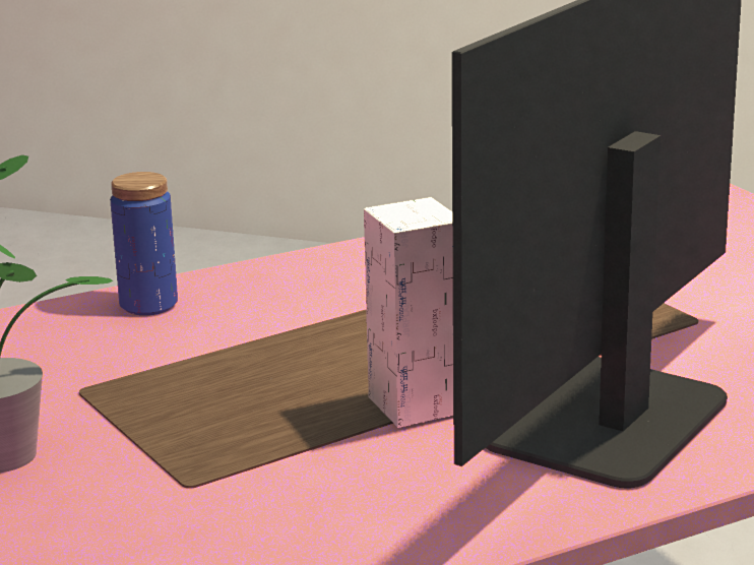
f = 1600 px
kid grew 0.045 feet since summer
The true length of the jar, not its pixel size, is 0.5 feet.
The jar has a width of 0.2 feet.
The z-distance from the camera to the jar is 5.7 feet.
